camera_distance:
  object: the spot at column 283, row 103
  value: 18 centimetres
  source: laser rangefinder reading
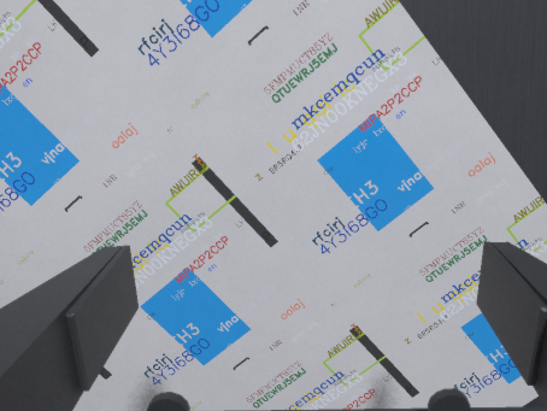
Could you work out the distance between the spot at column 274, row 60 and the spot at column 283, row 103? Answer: 1.6 centimetres
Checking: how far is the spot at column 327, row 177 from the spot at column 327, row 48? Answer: 4.9 centimetres
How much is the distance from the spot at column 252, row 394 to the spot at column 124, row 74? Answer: 14.8 centimetres
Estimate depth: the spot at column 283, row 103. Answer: 18 centimetres
